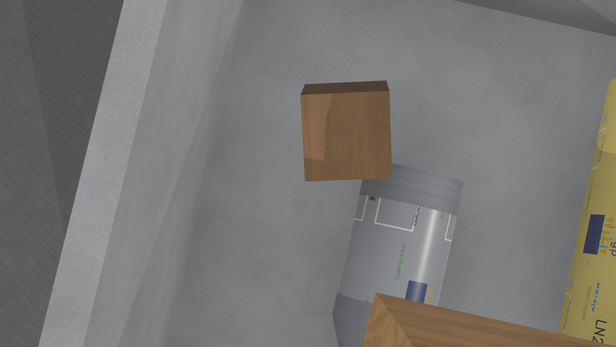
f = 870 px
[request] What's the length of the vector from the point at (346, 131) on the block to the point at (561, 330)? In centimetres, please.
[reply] 12 centimeters
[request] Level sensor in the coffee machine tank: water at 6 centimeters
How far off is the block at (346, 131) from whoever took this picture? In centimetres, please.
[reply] 33 centimeters
